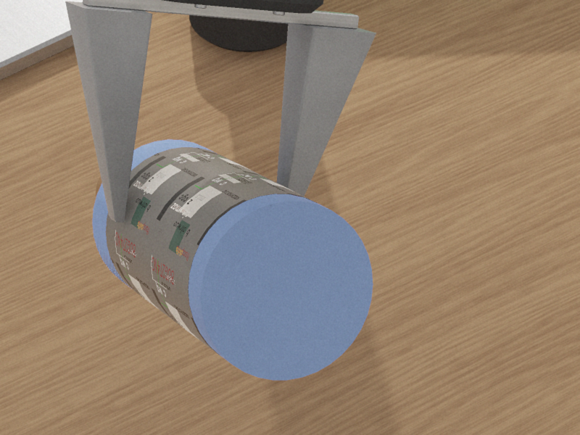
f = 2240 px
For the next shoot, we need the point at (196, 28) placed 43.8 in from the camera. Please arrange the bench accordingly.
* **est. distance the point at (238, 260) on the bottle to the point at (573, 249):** 13.7 in
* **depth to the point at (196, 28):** 50.4 in
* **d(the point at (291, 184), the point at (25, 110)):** 12.5 in
